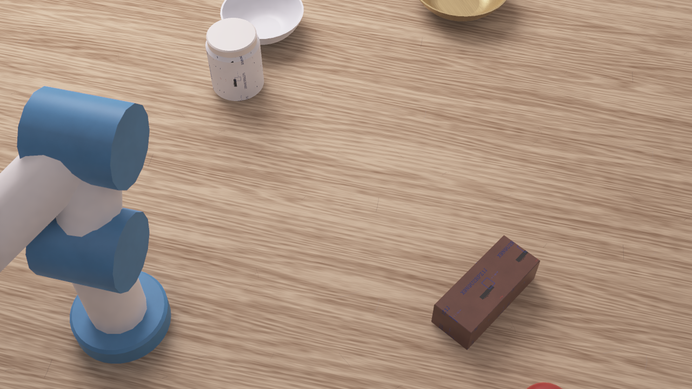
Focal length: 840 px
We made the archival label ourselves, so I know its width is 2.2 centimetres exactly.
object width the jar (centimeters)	8.2
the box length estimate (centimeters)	15.9
